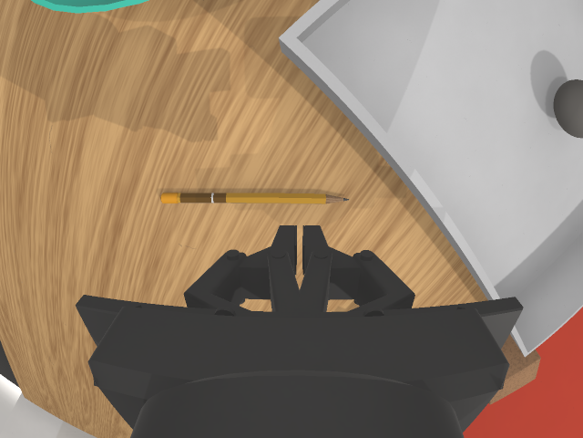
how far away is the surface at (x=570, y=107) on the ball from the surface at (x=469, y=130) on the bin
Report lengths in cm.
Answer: 8.1
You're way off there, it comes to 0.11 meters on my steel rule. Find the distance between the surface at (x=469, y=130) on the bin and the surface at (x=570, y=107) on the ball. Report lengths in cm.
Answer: 11
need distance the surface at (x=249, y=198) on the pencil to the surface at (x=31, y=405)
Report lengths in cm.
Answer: 100.2
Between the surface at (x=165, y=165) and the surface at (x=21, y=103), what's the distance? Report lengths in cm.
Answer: 18.7
